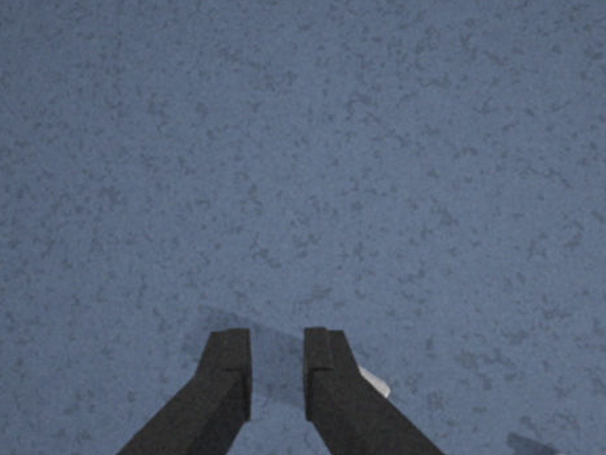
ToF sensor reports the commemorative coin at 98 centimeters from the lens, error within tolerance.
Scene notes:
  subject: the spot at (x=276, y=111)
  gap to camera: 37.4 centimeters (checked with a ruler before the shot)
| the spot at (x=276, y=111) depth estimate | 37.4 centimeters |
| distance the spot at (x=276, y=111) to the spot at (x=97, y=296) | 24.2 centimeters |
